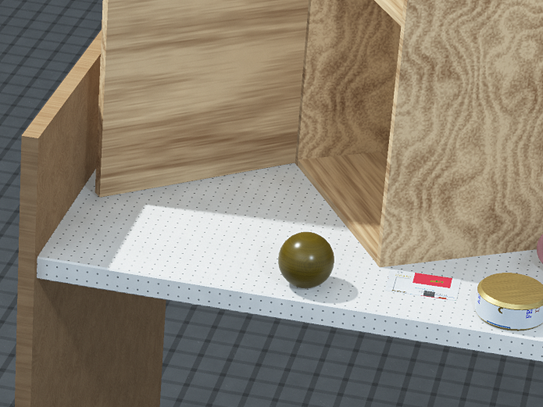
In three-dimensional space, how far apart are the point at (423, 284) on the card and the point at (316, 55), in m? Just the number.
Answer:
0.37
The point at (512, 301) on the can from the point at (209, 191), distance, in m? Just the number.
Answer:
0.47
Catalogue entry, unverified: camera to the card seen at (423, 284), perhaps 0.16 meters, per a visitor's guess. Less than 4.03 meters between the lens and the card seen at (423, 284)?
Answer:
yes
